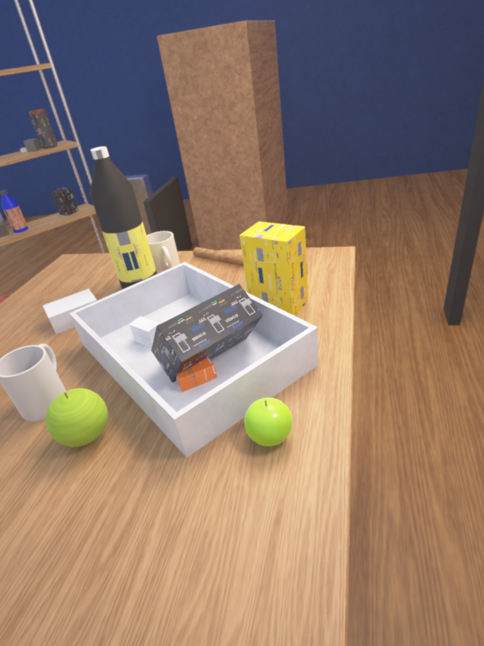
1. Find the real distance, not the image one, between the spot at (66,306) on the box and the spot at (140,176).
about 240.6 centimetres
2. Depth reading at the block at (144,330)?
about 75.6 centimetres
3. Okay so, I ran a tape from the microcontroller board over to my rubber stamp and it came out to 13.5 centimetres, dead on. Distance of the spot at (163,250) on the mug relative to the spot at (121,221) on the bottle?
about 15.1 centimetres
